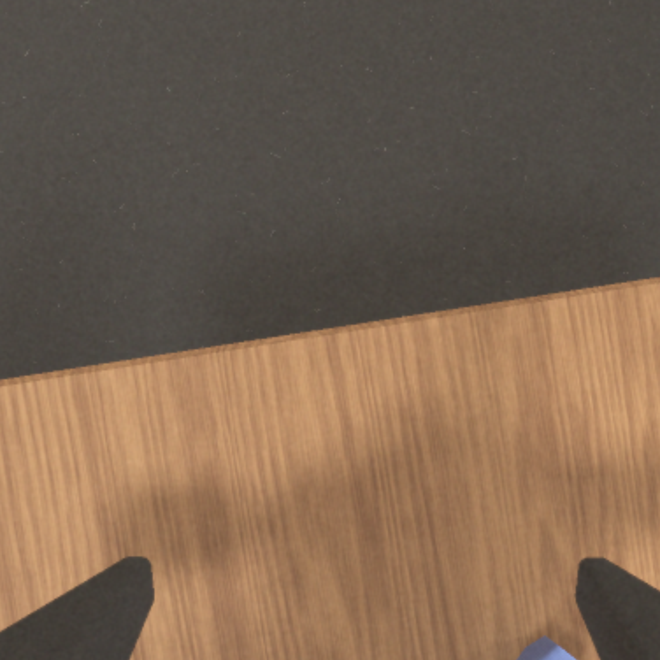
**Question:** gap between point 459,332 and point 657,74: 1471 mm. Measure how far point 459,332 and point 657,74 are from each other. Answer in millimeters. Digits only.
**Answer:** 1471

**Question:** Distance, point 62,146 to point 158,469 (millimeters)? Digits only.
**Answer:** 1223

